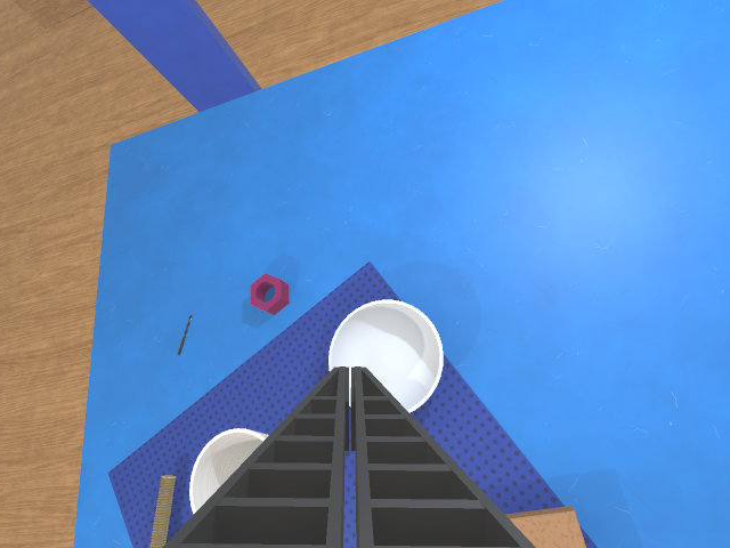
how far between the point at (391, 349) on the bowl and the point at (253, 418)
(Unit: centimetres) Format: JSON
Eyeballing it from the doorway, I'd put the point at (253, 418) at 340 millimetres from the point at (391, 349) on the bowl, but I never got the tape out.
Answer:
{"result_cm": 16.7}
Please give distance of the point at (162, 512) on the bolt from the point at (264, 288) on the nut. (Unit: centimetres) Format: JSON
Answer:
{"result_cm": 25.2}
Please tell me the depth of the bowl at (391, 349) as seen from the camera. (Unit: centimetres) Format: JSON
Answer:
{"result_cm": 46.7}
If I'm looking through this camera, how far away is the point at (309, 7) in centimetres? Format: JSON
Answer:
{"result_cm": 199.6}
